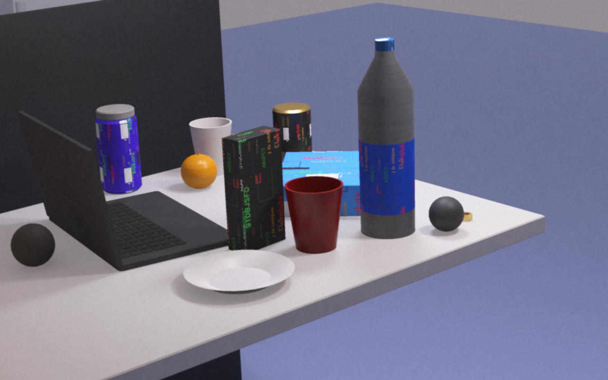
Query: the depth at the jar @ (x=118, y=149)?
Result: roughly 7 feet
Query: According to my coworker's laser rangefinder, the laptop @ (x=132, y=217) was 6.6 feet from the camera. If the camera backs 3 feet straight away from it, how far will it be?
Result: 9.6 feet
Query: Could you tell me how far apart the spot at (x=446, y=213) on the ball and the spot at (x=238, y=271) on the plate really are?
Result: roughly 1.2 feet
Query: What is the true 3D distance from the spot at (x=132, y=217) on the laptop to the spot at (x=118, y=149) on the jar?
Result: roughly 0.6 feet
